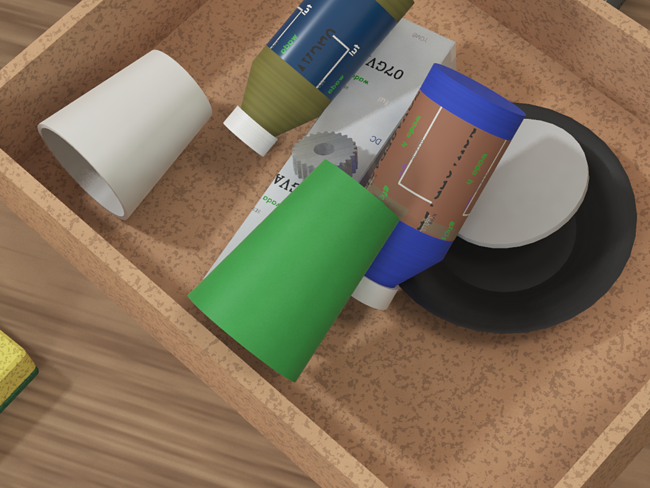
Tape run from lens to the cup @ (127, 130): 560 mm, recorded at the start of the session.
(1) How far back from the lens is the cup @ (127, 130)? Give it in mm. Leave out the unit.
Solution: 560
